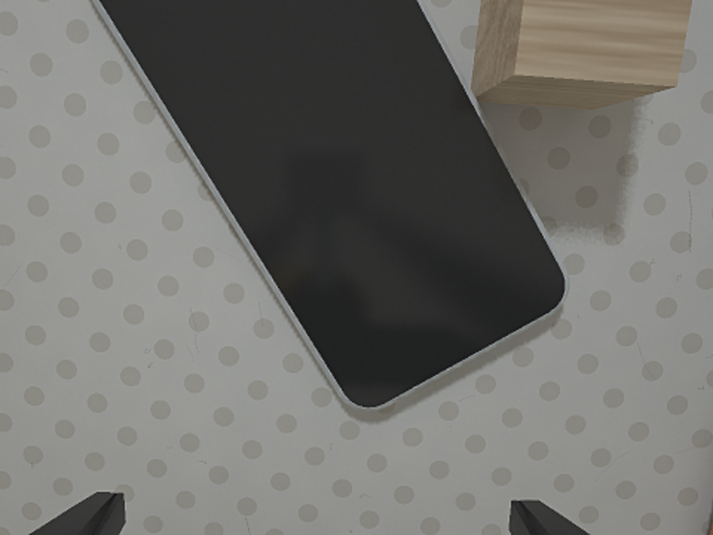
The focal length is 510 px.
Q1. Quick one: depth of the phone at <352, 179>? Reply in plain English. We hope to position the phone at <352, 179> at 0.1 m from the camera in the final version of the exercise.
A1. It's about 0.145 m away.

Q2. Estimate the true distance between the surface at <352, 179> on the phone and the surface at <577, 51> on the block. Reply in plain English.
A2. My estimate is 0.061 m.

